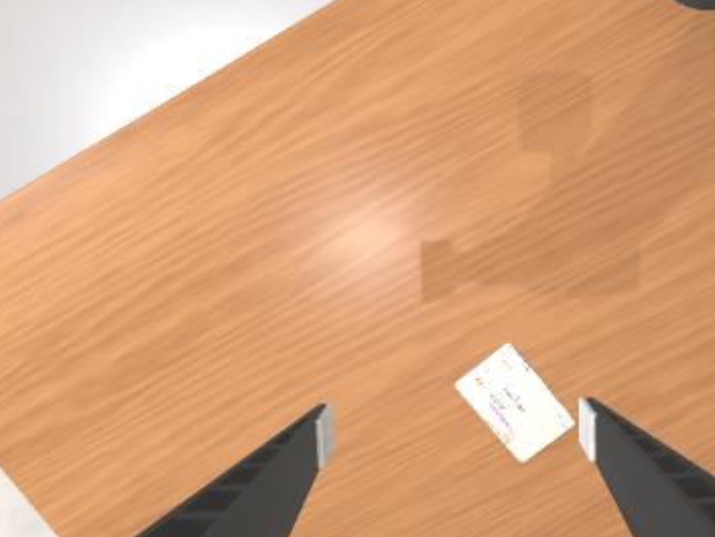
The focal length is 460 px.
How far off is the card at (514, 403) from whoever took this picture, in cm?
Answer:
33 cm
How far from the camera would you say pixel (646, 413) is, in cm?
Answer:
31 cm
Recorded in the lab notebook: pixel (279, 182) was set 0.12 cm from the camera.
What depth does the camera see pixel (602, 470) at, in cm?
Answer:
13 cm
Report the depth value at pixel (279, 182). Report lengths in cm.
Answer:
About 34 cm, going by the photo. Is 0.12 cm a typo?
